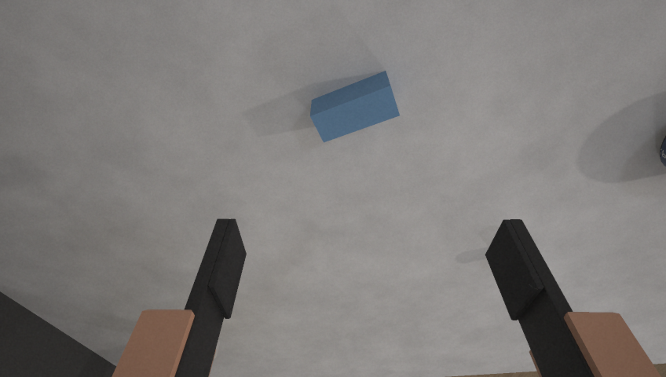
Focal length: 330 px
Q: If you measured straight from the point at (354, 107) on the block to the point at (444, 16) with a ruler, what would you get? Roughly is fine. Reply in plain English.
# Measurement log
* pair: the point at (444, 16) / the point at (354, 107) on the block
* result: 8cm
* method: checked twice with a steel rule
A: You said it's 8cm.
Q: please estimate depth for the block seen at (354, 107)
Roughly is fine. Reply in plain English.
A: 22cm.
